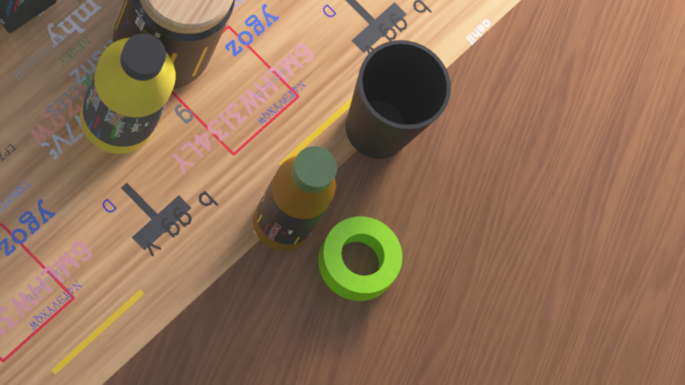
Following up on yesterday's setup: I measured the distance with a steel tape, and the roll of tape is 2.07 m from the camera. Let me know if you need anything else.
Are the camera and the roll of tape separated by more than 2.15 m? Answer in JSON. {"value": false}
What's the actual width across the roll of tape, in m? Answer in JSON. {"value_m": 0.05}
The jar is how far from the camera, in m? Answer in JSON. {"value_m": 2.01}
